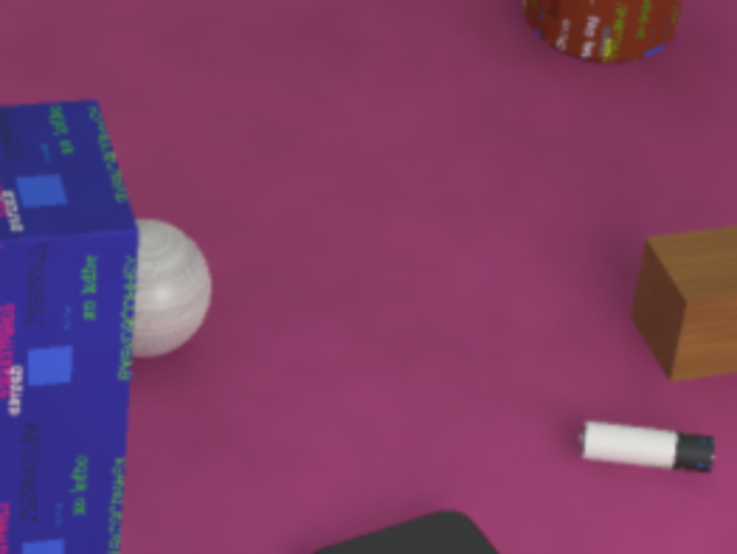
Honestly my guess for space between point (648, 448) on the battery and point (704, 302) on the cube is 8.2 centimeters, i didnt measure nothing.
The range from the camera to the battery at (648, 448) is 114.8 centimeters.
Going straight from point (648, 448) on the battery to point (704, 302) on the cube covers 6.7 centimeters.
